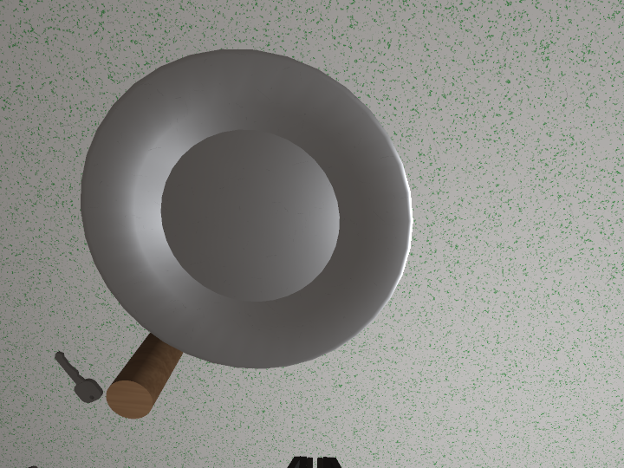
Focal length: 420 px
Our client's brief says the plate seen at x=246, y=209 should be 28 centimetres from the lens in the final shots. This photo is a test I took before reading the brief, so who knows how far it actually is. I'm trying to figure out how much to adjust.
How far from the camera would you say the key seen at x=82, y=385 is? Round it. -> It's 35 centimetres away.
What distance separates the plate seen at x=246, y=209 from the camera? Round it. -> Somewhere near 29 centimetres.
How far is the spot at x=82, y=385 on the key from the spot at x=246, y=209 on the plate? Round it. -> Around 21 centimetres.
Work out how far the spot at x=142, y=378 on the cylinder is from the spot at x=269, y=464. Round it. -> Estimated: 16 centimetres.
